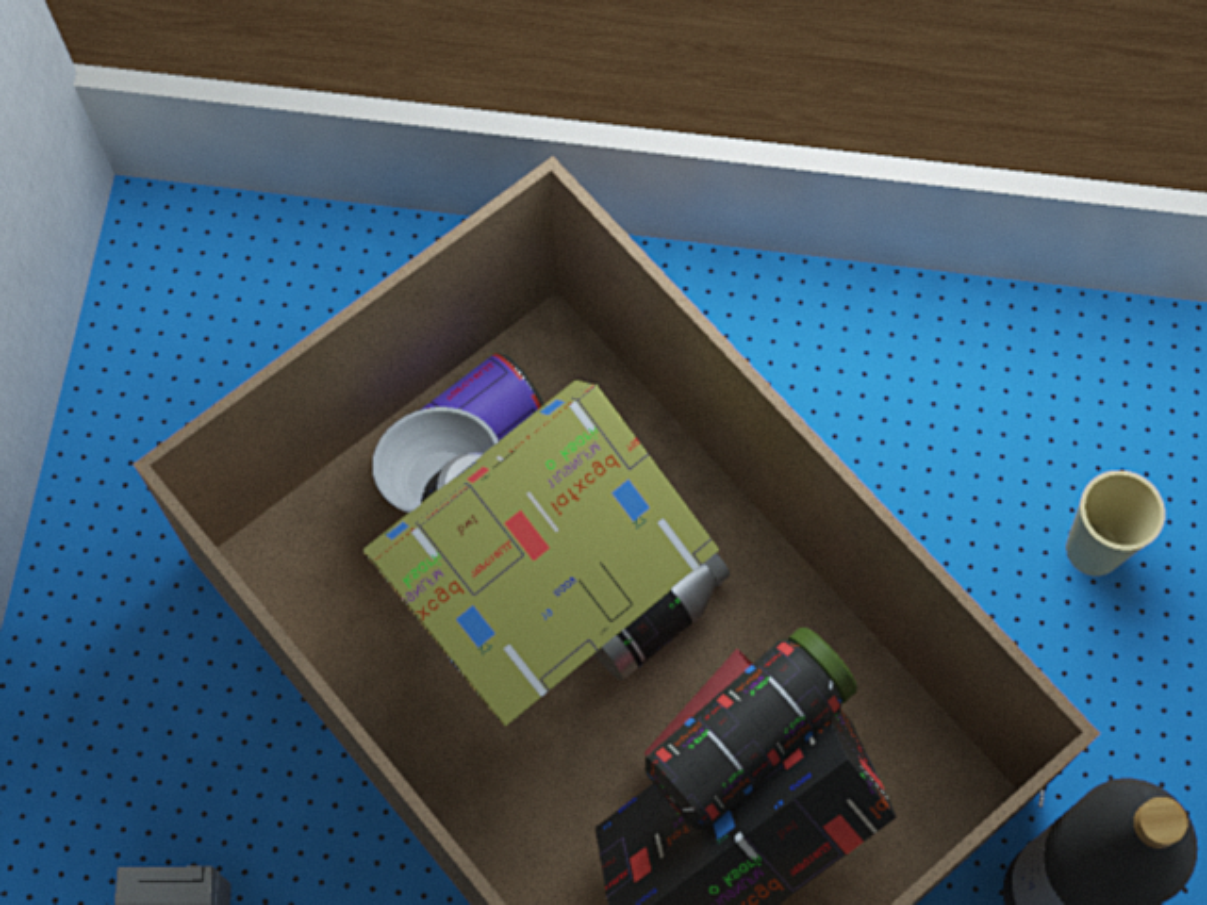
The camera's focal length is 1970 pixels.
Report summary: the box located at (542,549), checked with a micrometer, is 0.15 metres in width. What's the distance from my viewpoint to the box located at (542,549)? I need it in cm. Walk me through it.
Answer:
True span = 15.0 cm (given)
Edge pixels: (433, 638), (654, 462)
Span in pixels = sqrt((654 - 433)^2 + (638 - 462)^2) = 283 px
Depth = focal length * true span / span in pixels = 1970 * 15.0 / 283 = 104.4 cm
